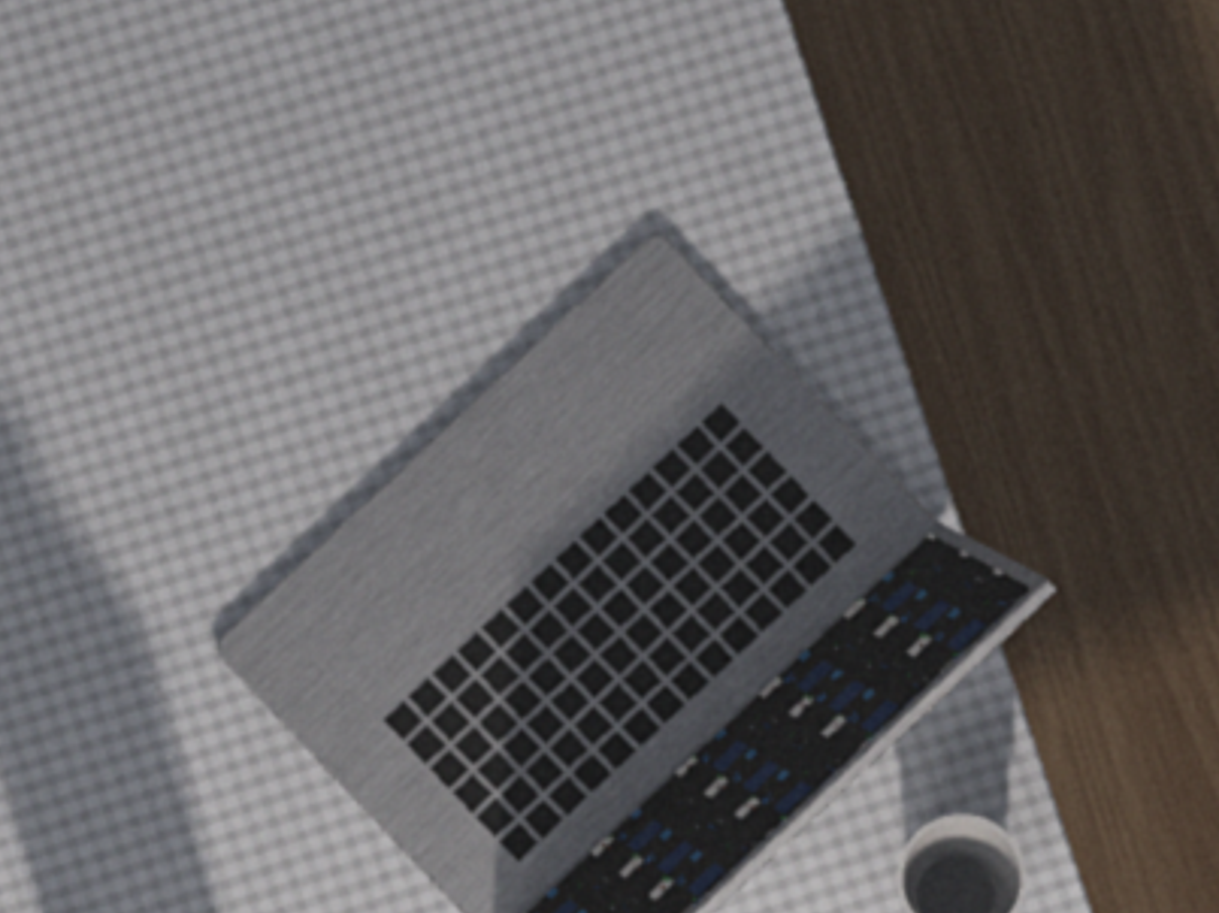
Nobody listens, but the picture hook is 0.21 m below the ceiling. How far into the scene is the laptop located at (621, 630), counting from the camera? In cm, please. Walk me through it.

Real span ≈ 34.6 cm
Opposite edges: (394, 843), (839, 424)
Apparent span = √((839 − 394)² + (843 − 424)²) = 611 px
Focal length ≈ 9330 px
Depth = focal length × real span / apparent span = 9330 × 34.6 / 611 = 528.3 cm
